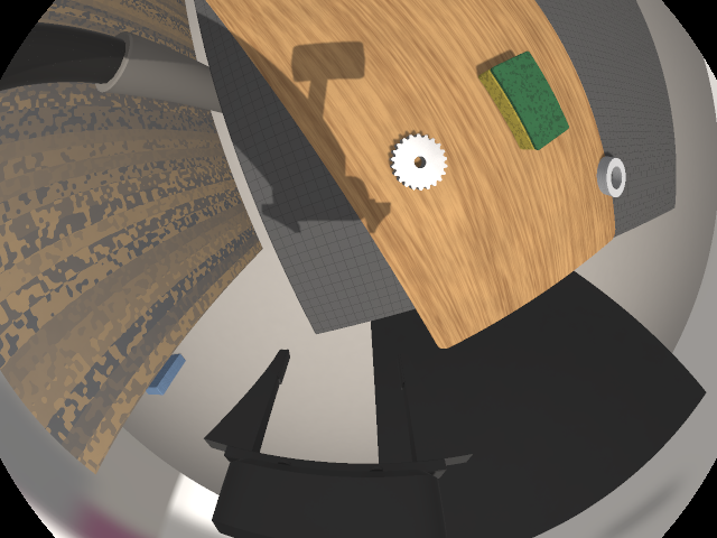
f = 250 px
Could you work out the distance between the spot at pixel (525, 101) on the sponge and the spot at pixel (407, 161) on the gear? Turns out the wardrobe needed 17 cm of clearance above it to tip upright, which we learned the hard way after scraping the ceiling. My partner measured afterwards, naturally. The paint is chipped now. around 13.7 cm
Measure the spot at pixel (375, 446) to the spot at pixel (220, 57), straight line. around 215.5 cm
